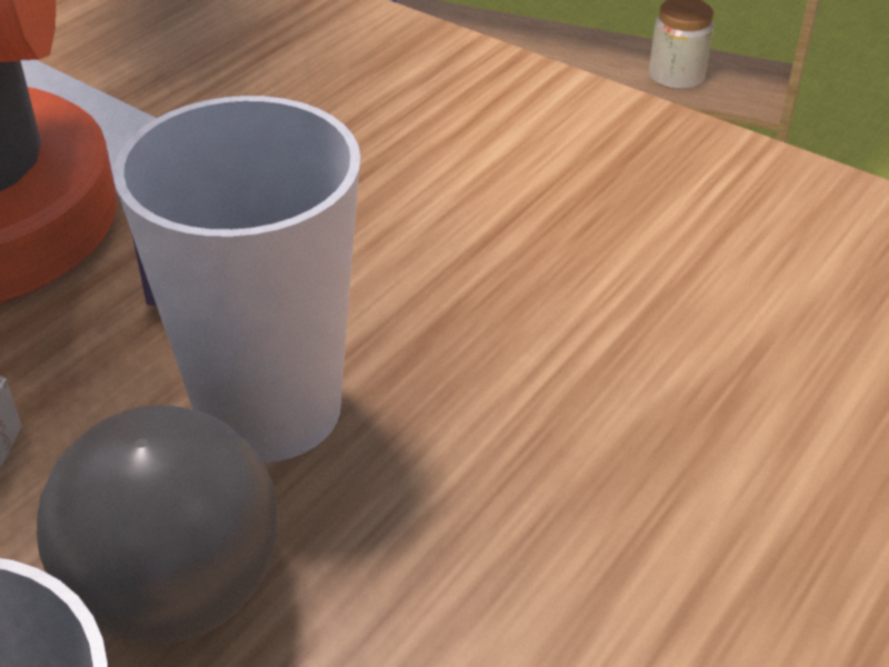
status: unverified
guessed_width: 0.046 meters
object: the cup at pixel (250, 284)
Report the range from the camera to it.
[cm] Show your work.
Physical span ≈ 6.8 cm
Edges: (158, 309), (352, 242)
Apparent span = √((352 - 158)² + (309 - 242)²) = 205 px
Focal length ≈ 1230 px
Depth = focal length · physical span / apparent span = 1230 · 6.8 / 205 = 40.8 cm
